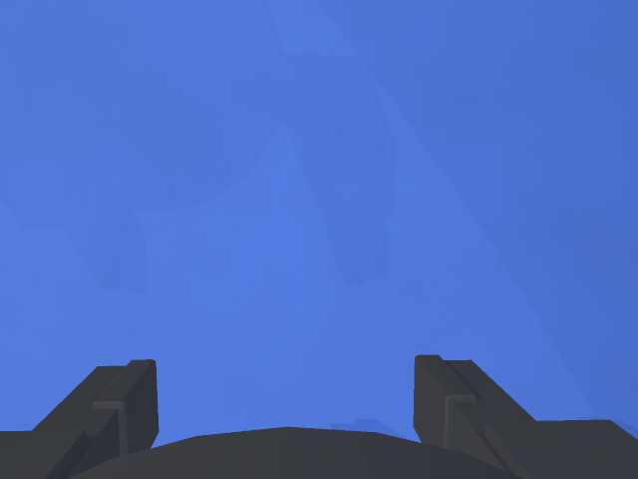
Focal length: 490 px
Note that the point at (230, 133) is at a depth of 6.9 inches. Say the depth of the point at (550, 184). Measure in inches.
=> 7.4 inches
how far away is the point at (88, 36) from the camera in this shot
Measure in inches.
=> 6.6 inches
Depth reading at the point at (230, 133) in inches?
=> 6.9 inches
